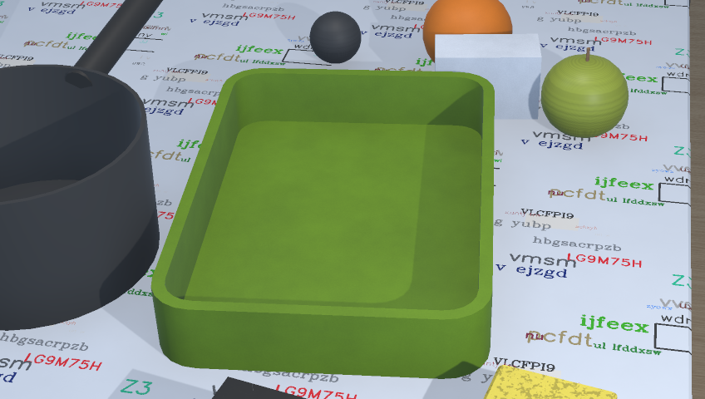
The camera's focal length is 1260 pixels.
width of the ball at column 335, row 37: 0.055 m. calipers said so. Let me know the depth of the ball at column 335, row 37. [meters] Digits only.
1.365
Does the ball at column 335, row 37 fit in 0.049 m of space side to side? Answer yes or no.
no
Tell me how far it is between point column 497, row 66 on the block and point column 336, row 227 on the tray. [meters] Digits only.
0.254
